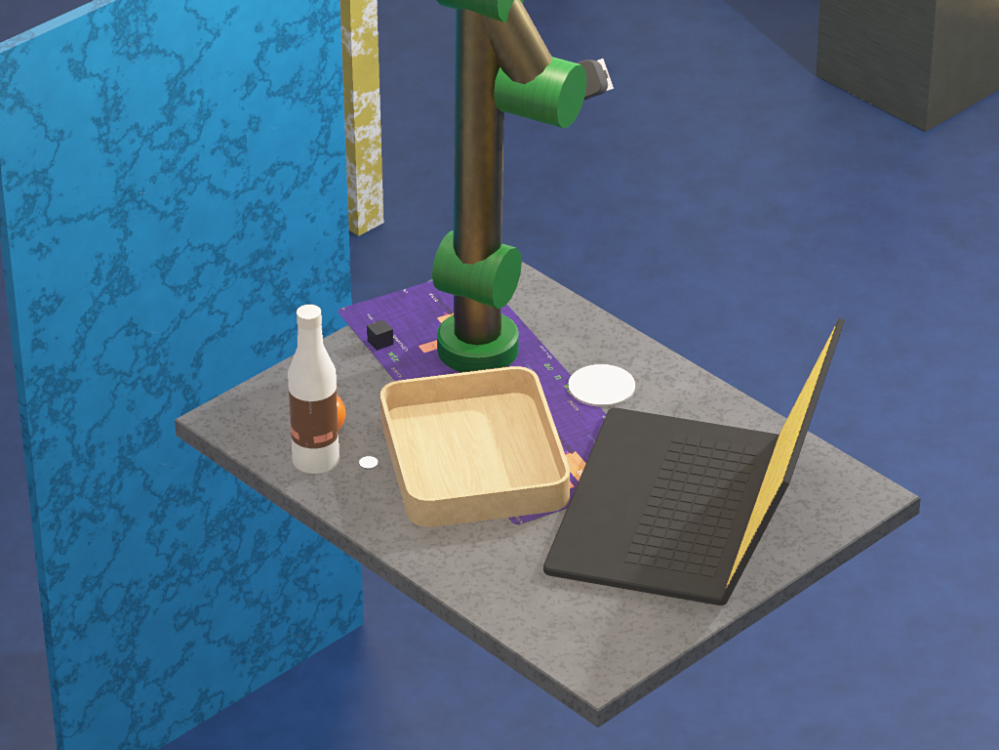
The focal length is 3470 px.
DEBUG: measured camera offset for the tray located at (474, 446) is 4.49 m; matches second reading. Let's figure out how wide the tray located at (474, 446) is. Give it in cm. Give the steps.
Depth = 449.0 cm (given)
Edge pixels: (391, 457), (557, 435)
Apparent span = √((557 - 391)² + (457 - 435)²) = 167 px
Actual span = depth × apparent span / focal length = 449.0 × 167 / 3470 = 21.6 cm
